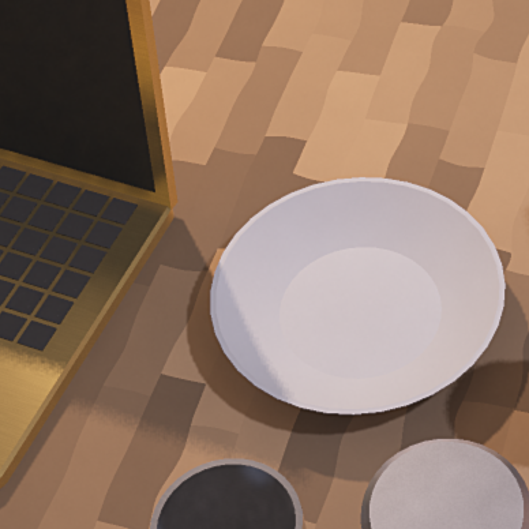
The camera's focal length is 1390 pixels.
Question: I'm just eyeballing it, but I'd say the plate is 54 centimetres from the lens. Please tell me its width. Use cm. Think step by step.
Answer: Depth ≈ 76.8 cm
Edge pixels: (210, 295), (503, 295)
Apparent span = 503 − 210 = 293 px
Actual span = depth × apparent span ÷ focal length = 76.8 × 293 ÷ 1390 = 16.2 cm
